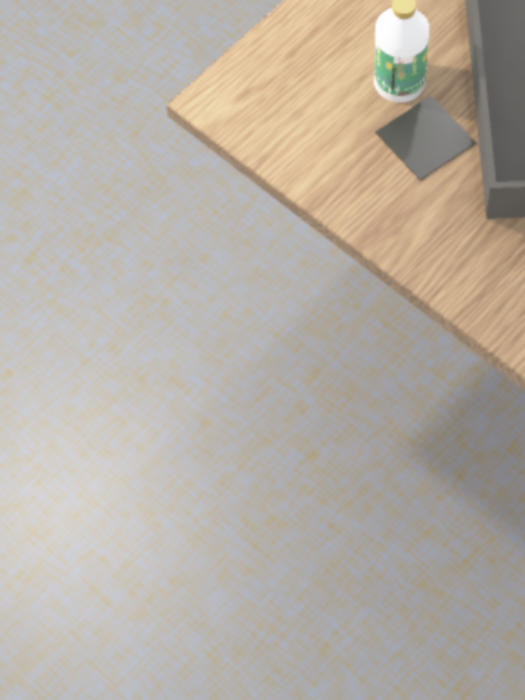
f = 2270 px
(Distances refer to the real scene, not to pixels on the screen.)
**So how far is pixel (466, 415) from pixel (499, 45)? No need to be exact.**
69 centimetres

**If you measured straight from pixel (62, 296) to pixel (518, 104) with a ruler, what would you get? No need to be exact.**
93 centimetres

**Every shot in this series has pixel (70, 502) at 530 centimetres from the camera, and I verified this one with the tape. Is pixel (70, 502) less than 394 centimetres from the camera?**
no

